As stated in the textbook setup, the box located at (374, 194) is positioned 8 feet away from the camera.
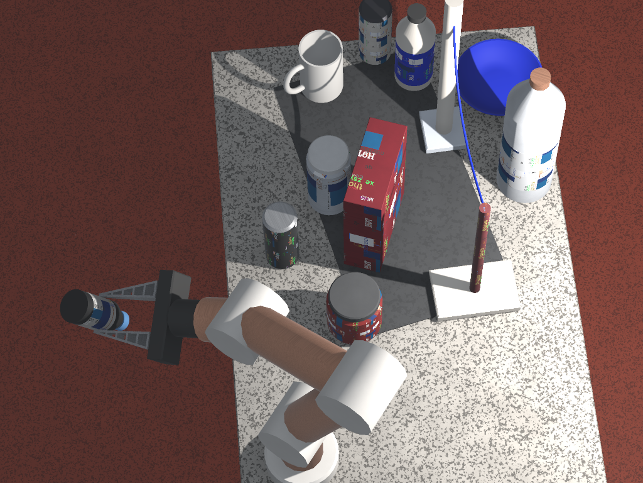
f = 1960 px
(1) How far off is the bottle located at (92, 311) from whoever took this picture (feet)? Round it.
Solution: The distance between the lens and the bottle located at (92, 311) is 8 feet.
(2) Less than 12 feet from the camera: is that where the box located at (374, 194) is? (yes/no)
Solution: yes
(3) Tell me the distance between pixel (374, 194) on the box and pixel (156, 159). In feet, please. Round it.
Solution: A straight line from pixel (374, 194) on the box to pixel (156, 159) would be 3 feet long.
